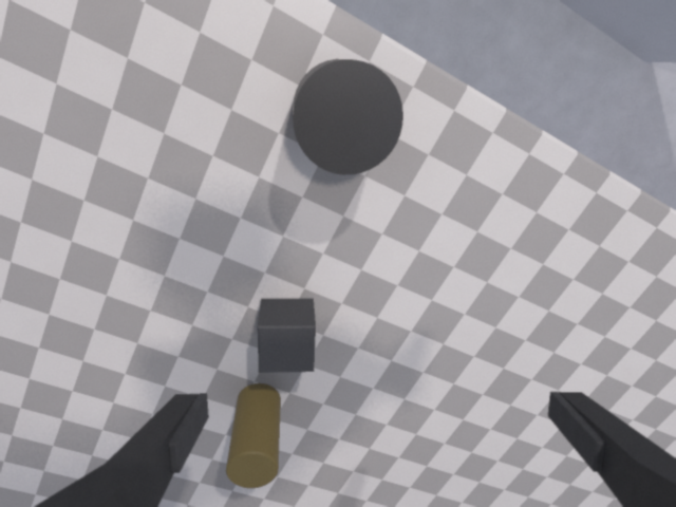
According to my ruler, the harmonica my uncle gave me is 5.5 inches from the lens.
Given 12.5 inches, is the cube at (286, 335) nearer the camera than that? yes
